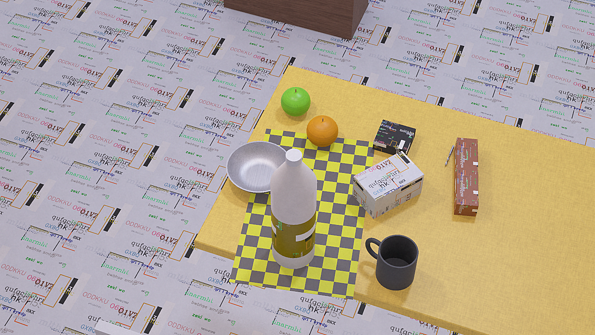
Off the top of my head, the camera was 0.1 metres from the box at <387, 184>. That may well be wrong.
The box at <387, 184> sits 2 metres from the camera.
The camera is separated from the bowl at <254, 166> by 2.1 metres.
